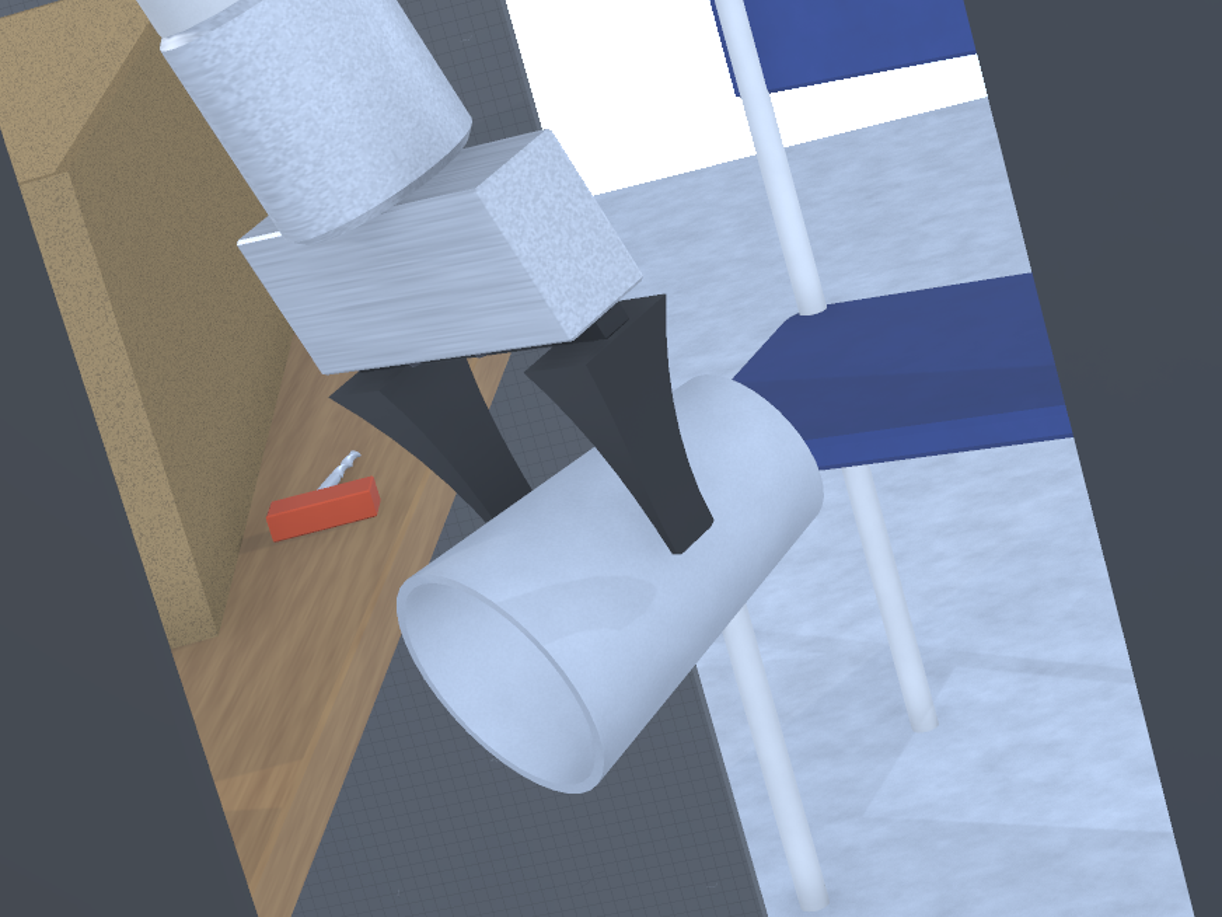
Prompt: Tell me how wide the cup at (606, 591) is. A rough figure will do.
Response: 0.06 metres.

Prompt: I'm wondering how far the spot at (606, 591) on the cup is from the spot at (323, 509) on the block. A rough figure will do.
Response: 0.73 metres.

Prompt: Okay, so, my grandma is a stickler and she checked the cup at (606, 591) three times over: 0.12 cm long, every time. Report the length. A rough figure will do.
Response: About 0.12 metres, going by the photo. Is 0.12 cm a typo?

